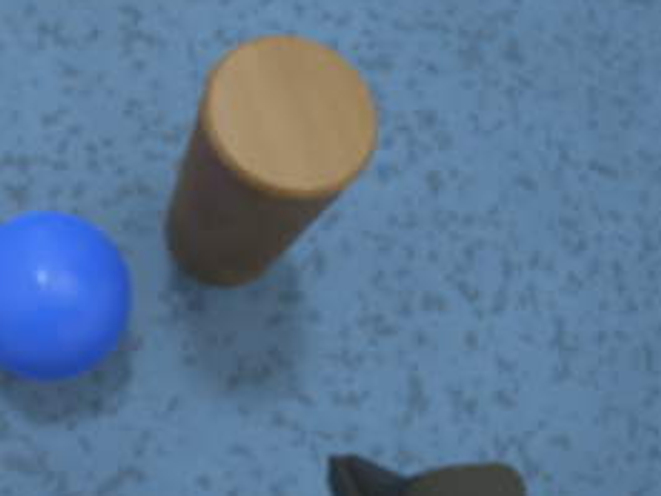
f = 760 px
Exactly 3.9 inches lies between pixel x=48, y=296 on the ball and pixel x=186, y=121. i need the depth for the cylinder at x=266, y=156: 6.4 inches
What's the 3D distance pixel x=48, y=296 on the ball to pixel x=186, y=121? 3.9 inches
